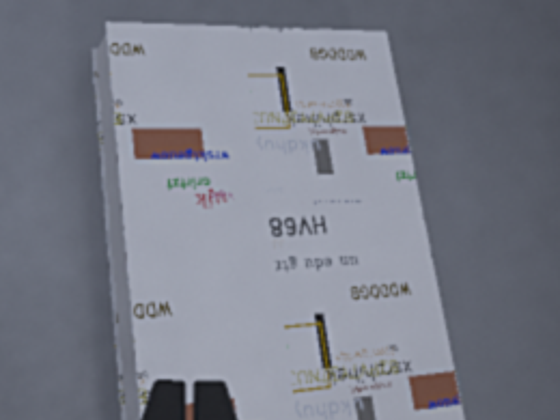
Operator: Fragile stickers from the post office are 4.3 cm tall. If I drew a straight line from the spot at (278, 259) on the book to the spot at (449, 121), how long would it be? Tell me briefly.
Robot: Straight line: 13.5 cm.
